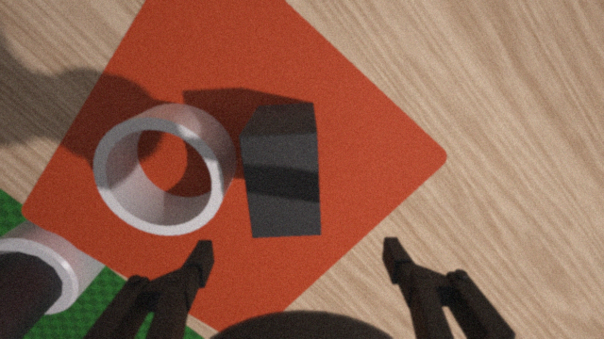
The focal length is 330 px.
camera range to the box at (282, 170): 0.191 meters.
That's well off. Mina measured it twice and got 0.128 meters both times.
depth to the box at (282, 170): 0.128 meters.
